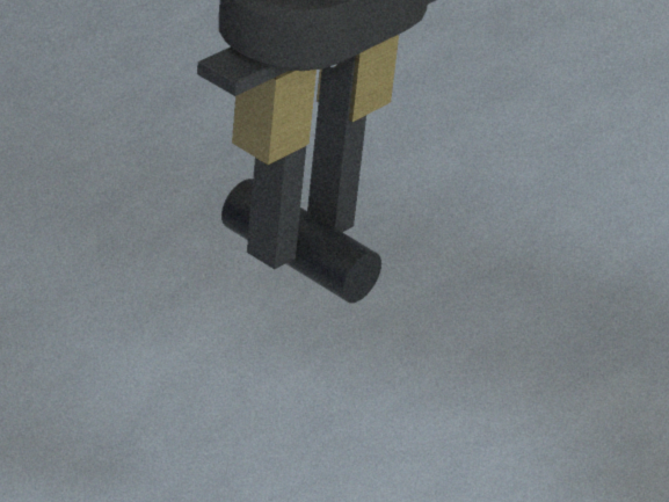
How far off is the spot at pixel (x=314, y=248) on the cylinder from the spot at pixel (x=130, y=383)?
My estimate is 43.6 cm.
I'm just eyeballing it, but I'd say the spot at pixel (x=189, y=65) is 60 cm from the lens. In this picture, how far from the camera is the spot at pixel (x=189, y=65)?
It's about 184.1 cm away.
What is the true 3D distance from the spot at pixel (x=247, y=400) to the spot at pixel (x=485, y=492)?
About 21.3 cm.
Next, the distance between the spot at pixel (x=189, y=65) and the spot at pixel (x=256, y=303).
Estimated: 46.4 cm.
